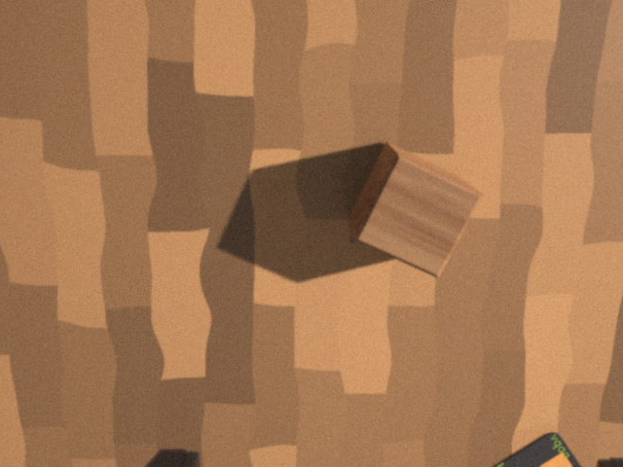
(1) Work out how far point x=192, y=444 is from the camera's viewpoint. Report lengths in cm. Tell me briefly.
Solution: It's 20.4 cm away.
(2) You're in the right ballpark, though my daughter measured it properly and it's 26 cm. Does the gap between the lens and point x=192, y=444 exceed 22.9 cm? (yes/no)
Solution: yes
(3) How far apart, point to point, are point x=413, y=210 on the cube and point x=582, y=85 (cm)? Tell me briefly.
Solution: It comes to 7.8 cm.
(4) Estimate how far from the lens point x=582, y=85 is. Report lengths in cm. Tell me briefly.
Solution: That's 22.7 cm.
